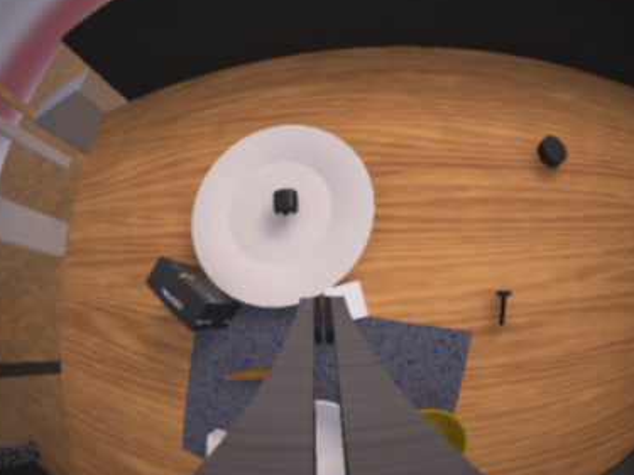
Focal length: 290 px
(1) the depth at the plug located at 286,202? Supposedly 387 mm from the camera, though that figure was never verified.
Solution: 345 mm.
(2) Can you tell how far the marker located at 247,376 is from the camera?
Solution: 319 mm.
